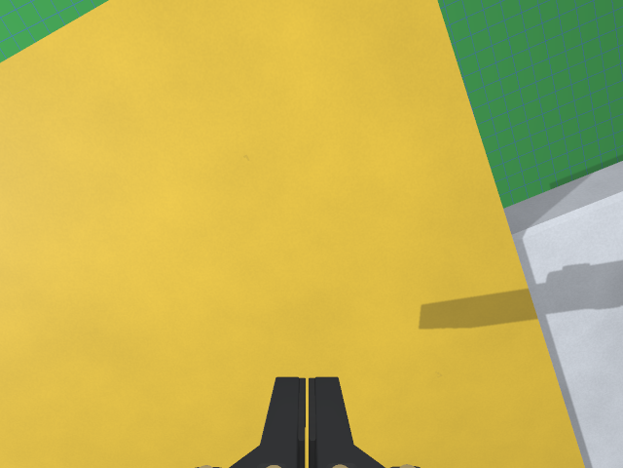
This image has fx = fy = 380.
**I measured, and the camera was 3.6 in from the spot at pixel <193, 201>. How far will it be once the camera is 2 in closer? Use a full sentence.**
Going by the figure you gave, it's 1.6 in.

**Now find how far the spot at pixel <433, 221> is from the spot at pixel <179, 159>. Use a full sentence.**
The straight-line distance between the spot at pixel <179, 159> and the spot at pixel <433, 221> is 2.5 in.

